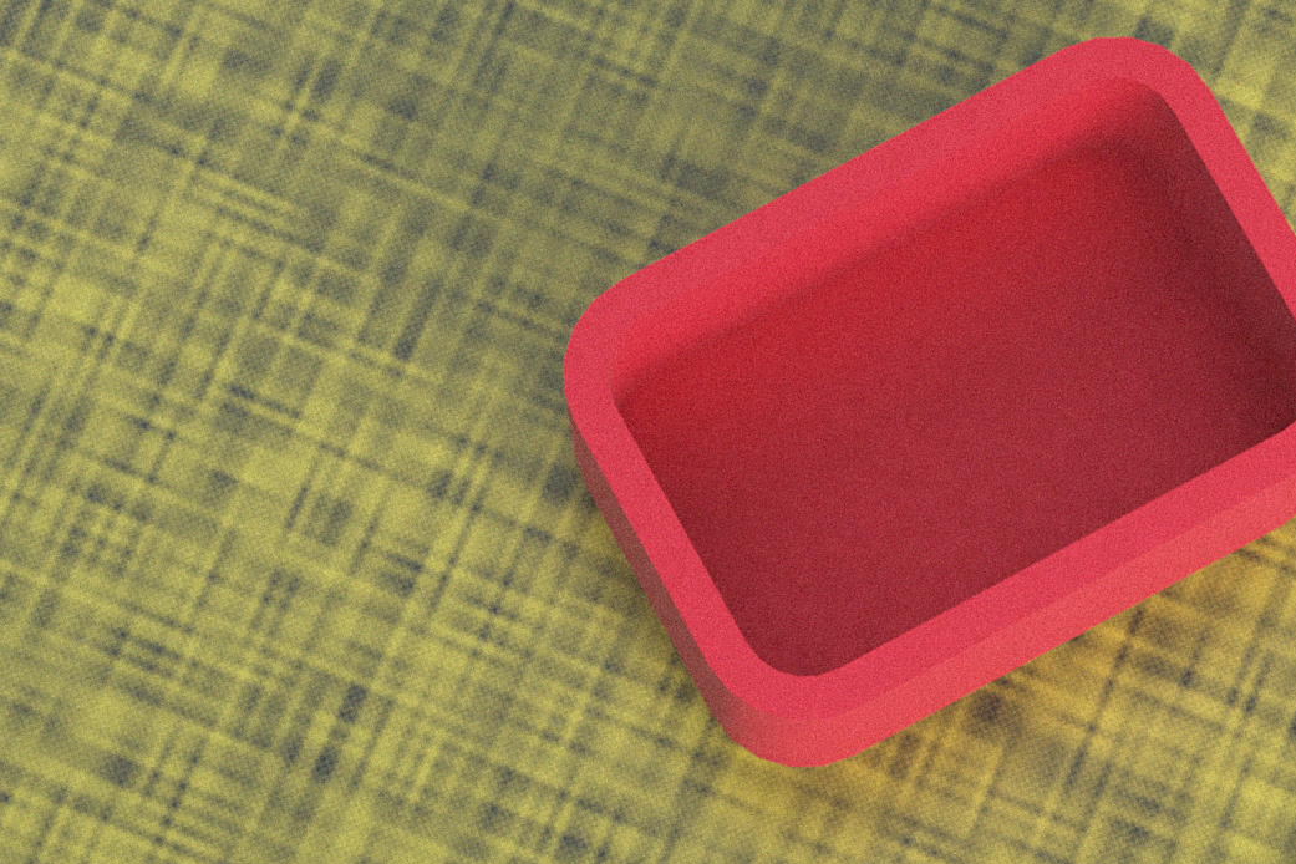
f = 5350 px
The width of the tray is 4 in.
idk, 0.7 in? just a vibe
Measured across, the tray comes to 4 in.
